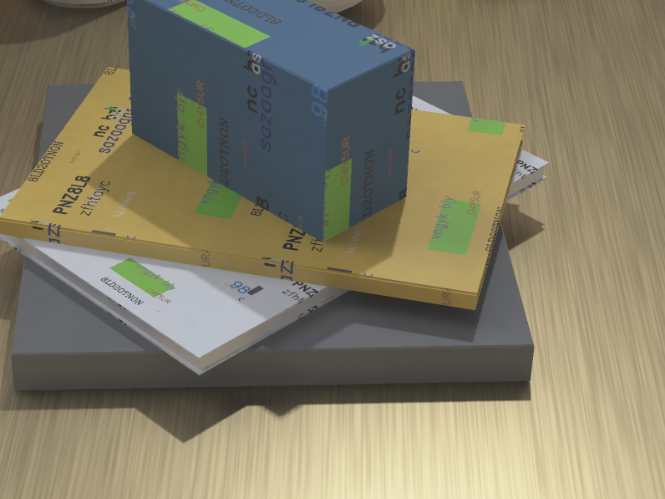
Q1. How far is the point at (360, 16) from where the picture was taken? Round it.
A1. about 114 cm

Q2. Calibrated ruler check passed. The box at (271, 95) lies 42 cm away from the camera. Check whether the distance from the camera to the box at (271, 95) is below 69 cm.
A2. yes

